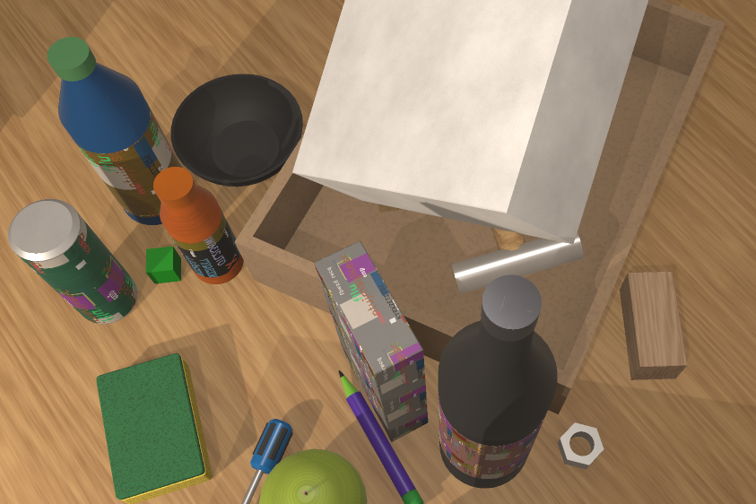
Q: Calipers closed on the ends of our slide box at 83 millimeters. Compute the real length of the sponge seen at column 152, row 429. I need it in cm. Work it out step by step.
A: Distance from the camera ≈ 66.1 cm
Edges: (137, 364), (165, 493)
Size in the image = sqrt((165 - 137)^2 + (493 - 364)^2) = 132 px
Focal length ≈ 810 px
Physical size = distance from the camera * size in the image / focal length = 66.1 * 132 / 810 = 10.8 cm
